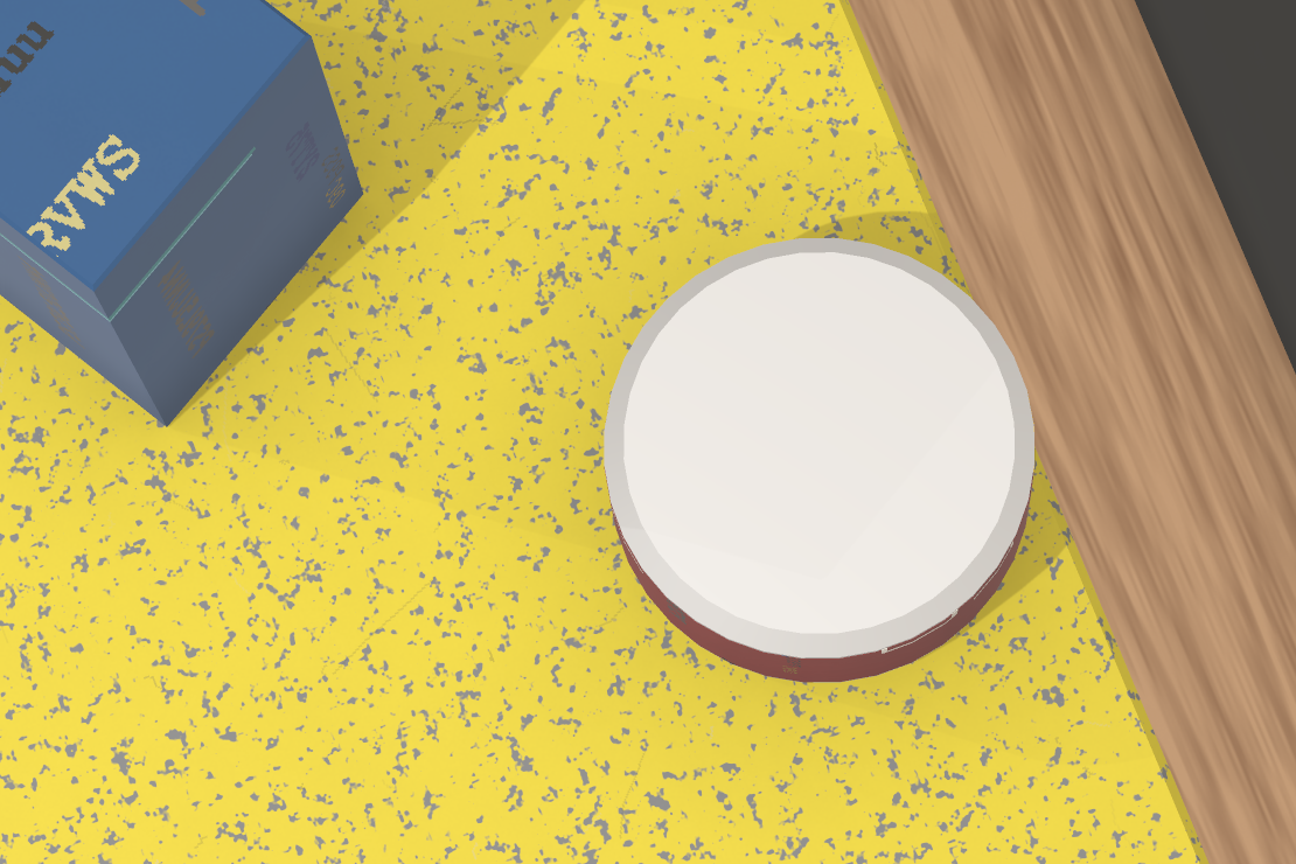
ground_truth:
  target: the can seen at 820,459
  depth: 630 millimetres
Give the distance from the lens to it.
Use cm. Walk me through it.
Distance from the camera = 63.0 cm (given)
No estimate is needed, so the answer is 63.0 cm.
